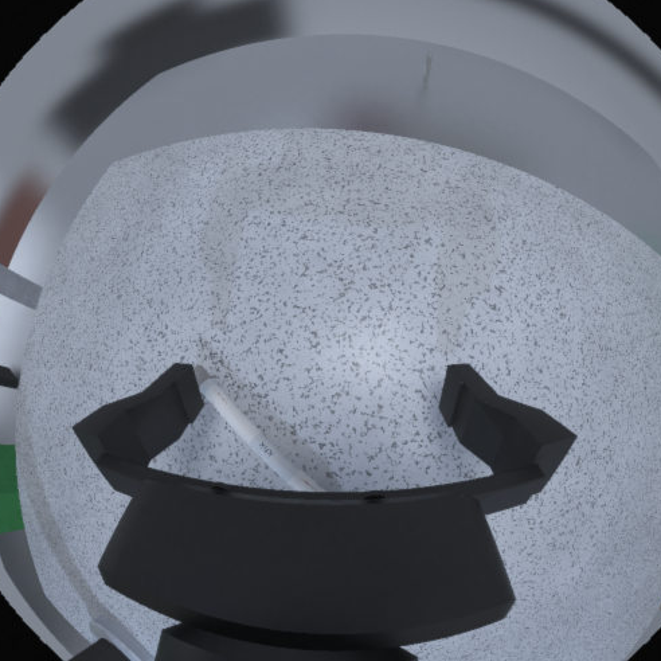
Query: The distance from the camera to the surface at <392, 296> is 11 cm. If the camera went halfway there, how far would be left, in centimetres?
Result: 5.5
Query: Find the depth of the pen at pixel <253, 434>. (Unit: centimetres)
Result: 9.3
